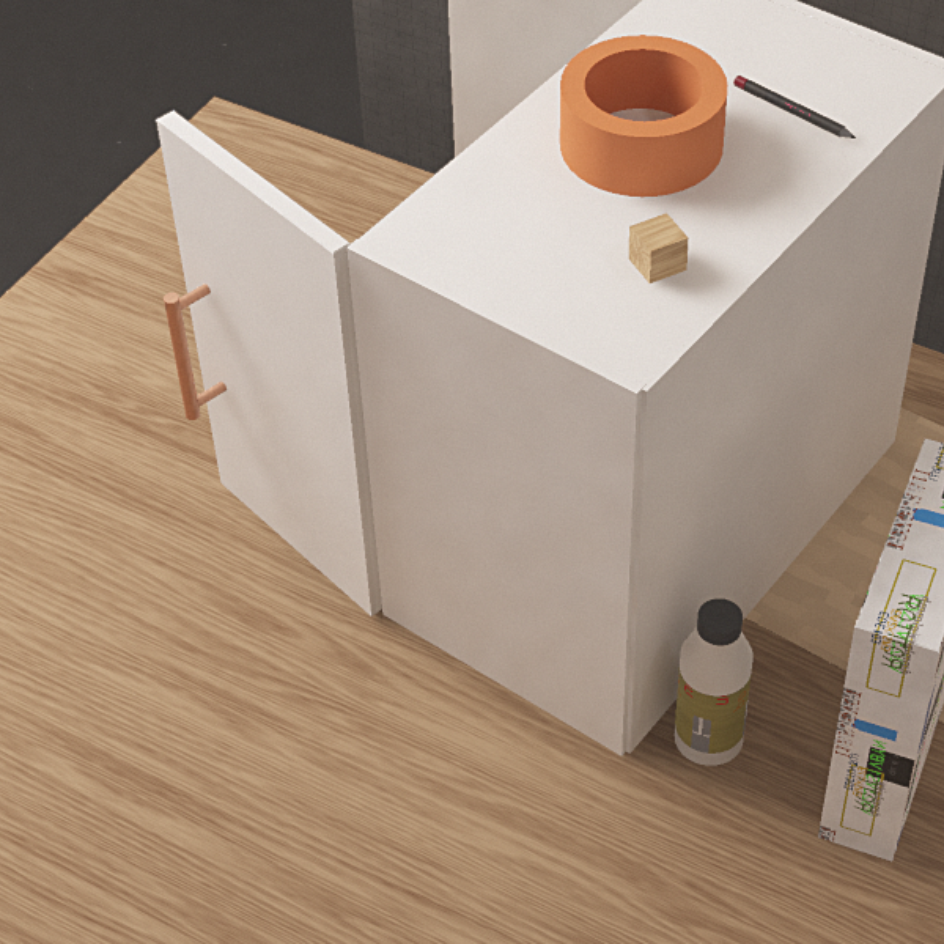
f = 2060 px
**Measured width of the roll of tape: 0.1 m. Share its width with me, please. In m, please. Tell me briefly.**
0.1 m, going by the figure you gave.

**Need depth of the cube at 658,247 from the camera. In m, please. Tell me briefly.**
The depth is 1.2 m.

